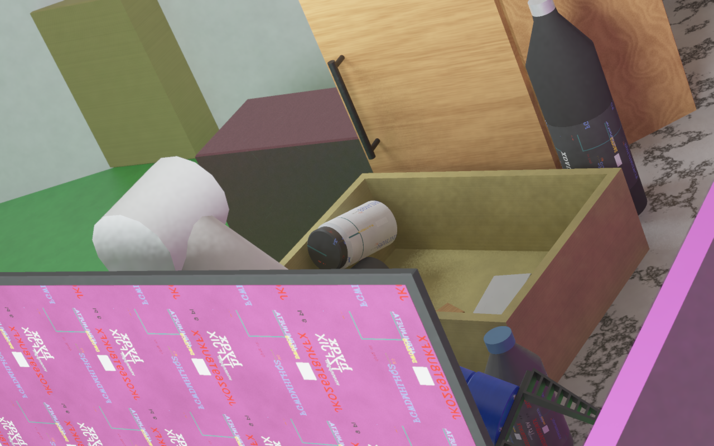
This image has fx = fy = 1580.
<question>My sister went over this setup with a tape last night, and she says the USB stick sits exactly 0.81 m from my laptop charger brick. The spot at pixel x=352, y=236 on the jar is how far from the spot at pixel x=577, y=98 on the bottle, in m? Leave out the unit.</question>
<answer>0.33</answer>
